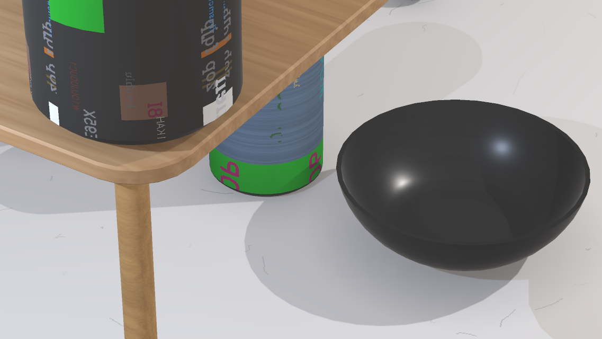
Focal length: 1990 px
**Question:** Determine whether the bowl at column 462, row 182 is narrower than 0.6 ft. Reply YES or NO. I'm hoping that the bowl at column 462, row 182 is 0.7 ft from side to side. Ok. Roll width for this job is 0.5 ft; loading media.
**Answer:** YES

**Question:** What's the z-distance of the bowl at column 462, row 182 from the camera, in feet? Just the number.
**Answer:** 4.2

